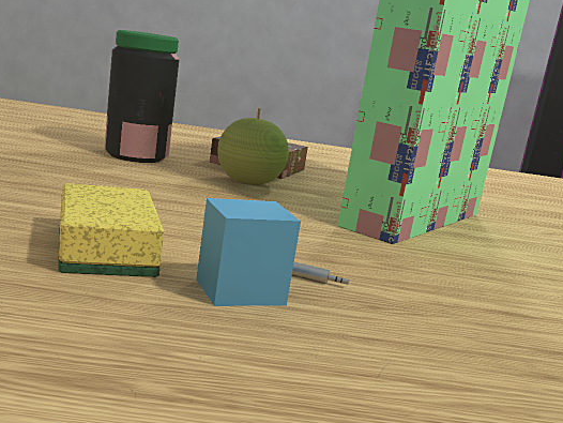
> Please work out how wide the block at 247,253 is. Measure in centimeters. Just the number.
5.7
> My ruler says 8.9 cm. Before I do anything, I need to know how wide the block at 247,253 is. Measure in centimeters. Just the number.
8.9
